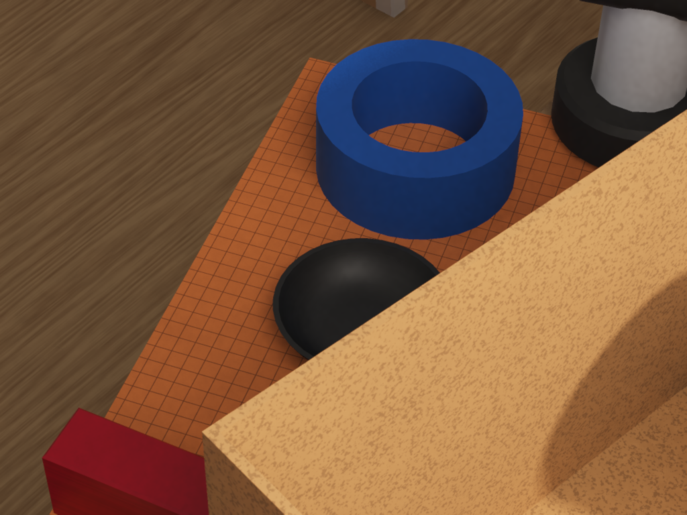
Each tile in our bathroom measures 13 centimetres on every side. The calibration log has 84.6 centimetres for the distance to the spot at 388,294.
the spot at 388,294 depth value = 84.6 centimetres
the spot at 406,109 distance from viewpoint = 93.6 centimetres
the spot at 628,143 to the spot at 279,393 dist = 42.3 centimetres
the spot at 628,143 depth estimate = 89.4 centimetres
